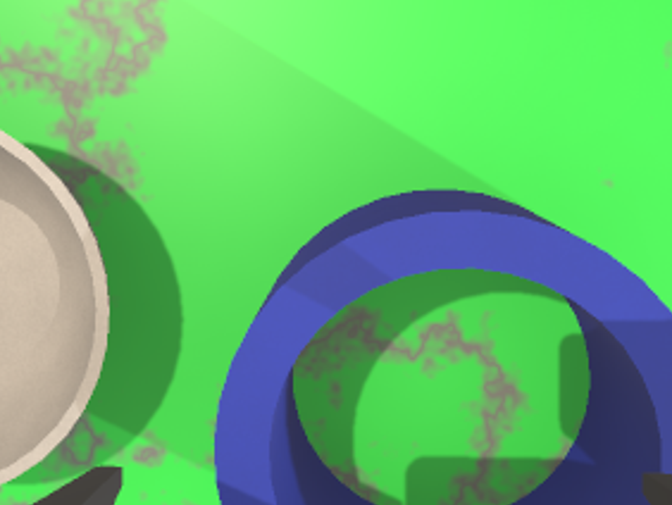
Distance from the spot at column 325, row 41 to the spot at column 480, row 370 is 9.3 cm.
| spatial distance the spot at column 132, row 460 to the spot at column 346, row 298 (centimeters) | 9.4 |
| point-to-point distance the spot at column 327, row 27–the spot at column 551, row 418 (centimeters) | 11.5 |
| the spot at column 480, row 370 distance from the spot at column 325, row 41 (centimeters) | 9.3 |
